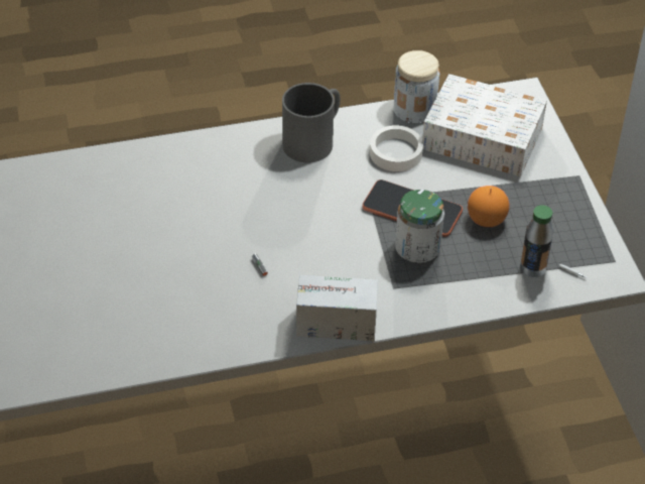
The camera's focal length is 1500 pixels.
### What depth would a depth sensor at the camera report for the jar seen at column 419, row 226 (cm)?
241

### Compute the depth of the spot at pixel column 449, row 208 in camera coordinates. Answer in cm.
255

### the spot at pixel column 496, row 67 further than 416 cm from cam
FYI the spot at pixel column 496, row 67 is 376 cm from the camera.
No.

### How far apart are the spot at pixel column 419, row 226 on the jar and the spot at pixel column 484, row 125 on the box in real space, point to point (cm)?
28

